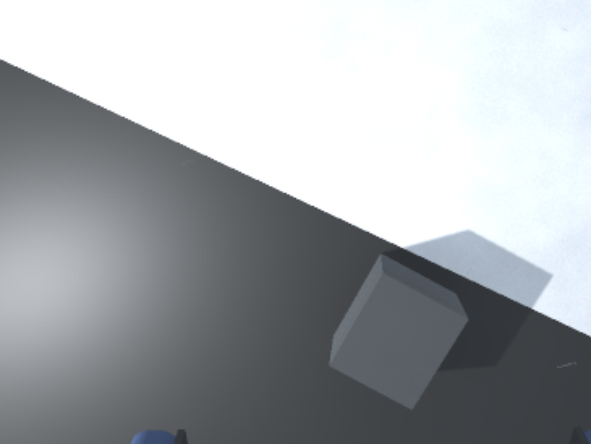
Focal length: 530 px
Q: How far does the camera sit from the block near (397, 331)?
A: 193 mm
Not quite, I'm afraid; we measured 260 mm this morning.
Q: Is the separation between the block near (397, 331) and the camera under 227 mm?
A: no
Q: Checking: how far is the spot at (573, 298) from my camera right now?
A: 282 mm
